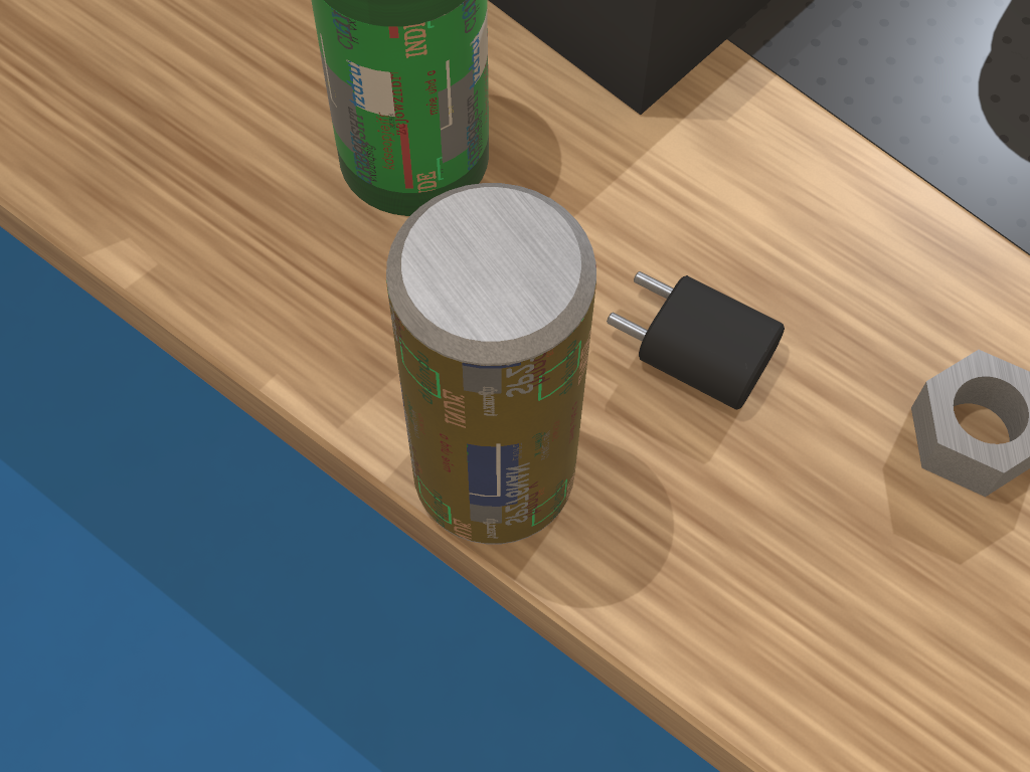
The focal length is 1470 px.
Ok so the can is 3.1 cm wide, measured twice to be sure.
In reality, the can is 3.1 cm wide.
